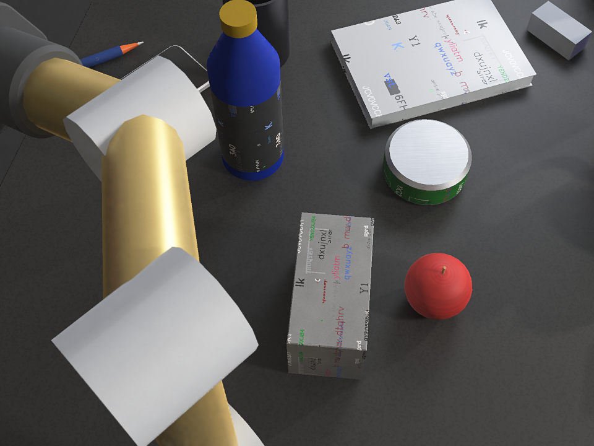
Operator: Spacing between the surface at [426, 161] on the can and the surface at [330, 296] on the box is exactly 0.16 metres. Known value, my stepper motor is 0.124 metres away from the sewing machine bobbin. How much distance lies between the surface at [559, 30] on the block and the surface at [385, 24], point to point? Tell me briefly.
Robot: Straight line: 0.159 metres.
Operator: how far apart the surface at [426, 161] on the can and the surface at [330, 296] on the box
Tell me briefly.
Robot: You said it's 0.16 metres.
